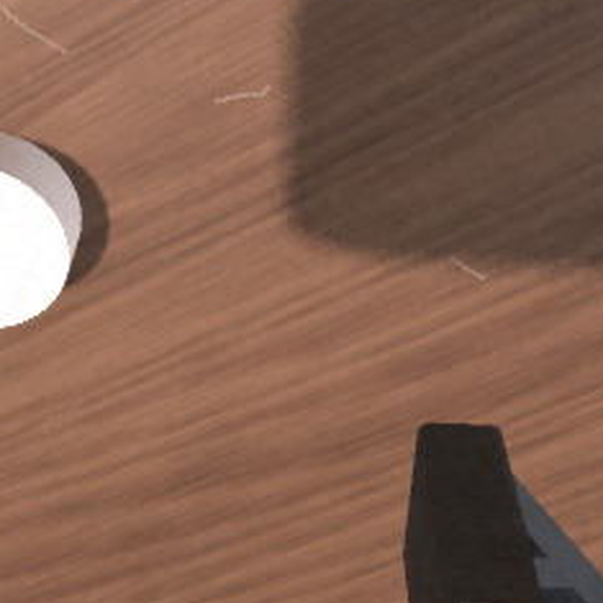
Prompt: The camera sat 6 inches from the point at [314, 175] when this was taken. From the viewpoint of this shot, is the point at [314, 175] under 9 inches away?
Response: Yep.

